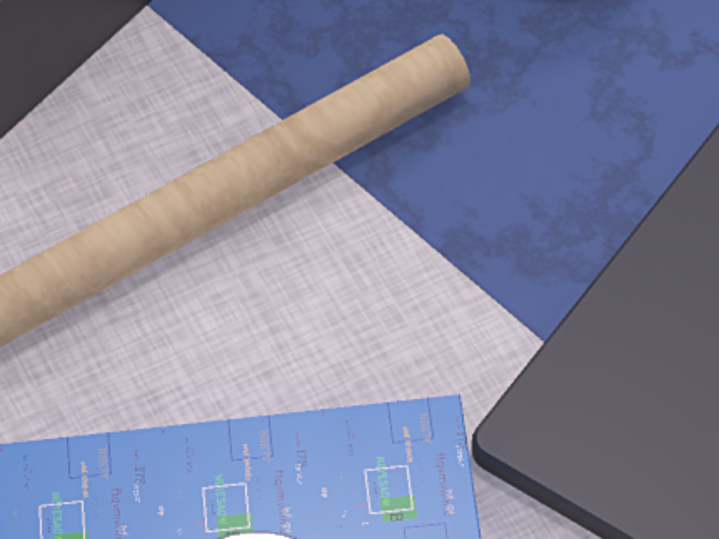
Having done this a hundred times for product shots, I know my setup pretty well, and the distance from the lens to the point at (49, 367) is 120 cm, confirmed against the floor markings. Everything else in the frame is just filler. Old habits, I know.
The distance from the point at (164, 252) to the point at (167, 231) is 1 cm.
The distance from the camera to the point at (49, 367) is 120 cm.
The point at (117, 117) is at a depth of 126.9 cm.
